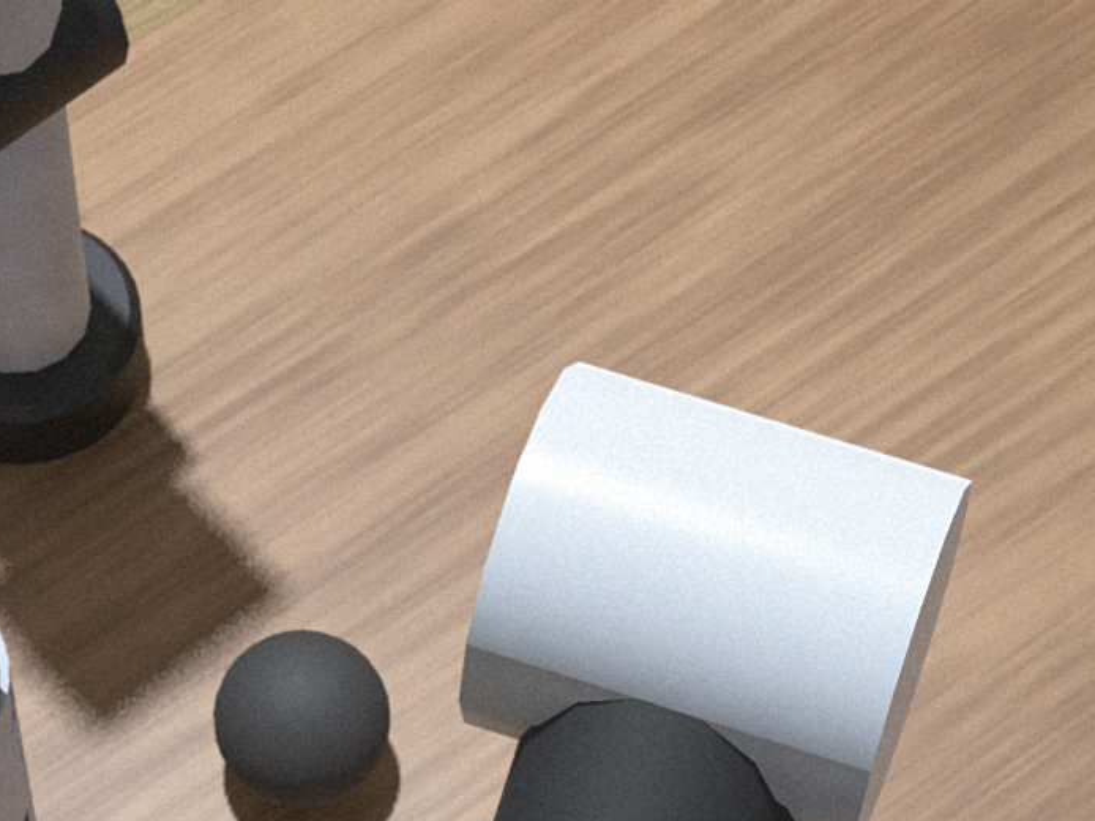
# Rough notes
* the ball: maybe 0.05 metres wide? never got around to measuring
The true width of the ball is 0.06 metres.
